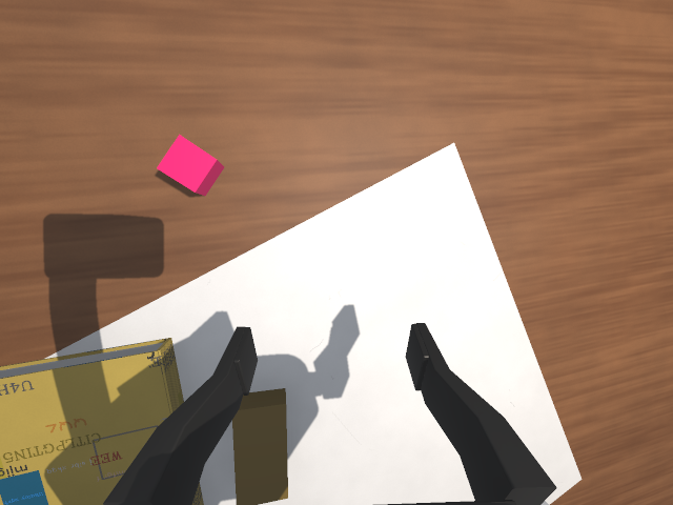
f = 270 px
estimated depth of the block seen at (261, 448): 17 cm.
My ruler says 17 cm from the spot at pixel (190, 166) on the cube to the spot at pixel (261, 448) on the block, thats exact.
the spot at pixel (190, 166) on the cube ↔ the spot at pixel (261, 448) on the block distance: 17 cm.
